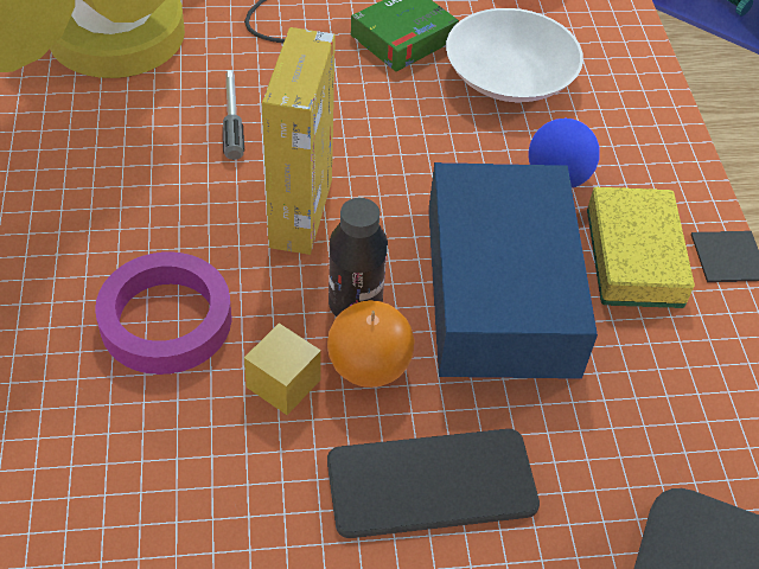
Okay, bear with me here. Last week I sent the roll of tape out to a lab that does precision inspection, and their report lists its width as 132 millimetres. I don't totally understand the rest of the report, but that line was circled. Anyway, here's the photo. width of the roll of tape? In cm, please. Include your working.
Real size ~ 13.2 cm (from the question)
So the width is 13.2 cm.
